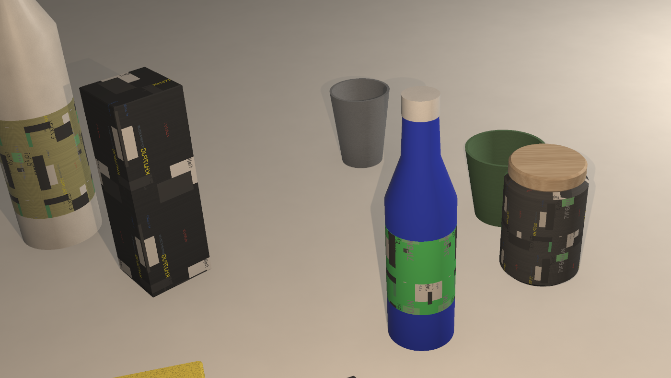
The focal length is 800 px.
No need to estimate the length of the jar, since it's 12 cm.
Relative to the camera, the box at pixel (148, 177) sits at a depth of 65.5 cm.
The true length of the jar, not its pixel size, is 12 cm.
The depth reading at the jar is 64.5 cm.
